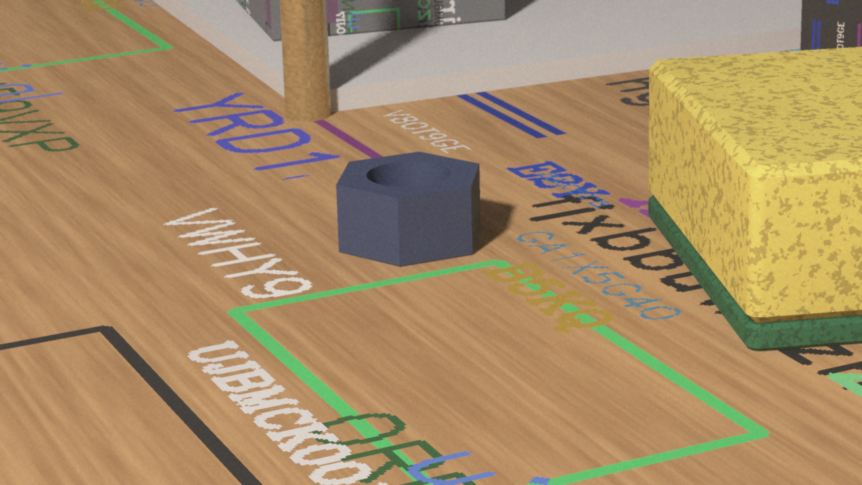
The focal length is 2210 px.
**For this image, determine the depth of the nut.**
Around 20.2 inches.

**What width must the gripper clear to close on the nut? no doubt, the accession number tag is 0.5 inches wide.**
Maybe 1.3 inches.

